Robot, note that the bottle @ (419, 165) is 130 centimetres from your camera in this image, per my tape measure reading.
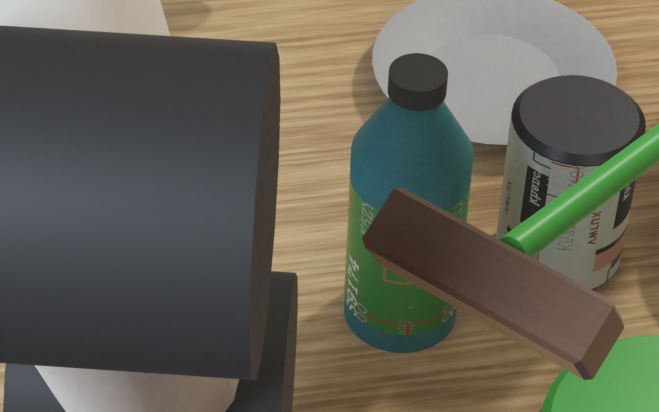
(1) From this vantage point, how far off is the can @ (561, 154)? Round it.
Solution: It's 137 centimetres away.
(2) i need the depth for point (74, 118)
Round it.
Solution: The camera is 71 centimetres from point (74, 118).
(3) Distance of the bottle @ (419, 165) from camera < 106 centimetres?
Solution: No
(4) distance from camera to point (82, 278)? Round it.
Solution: 71 centimetres from the camera.
